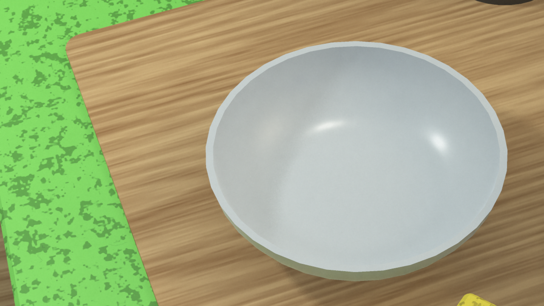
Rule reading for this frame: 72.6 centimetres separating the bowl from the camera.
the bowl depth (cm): 72.6
